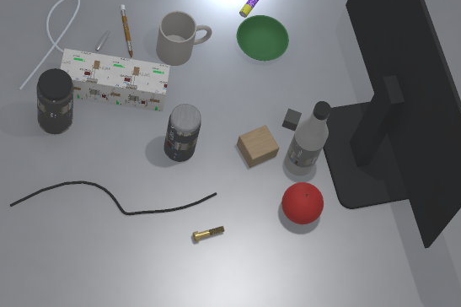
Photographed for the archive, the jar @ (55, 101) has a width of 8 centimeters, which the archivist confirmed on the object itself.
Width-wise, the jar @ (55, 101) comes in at 8 centimeters.
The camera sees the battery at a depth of 299 centimeters.
